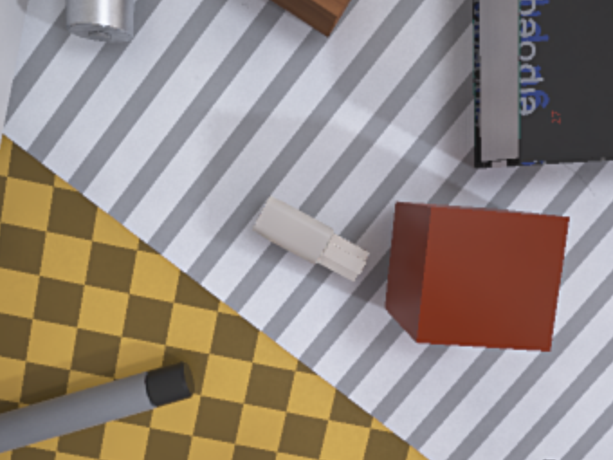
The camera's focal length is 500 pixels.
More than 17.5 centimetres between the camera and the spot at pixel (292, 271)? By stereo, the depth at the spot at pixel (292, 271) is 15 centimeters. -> No.
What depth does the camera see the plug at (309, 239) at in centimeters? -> 14
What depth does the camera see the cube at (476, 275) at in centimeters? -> 12
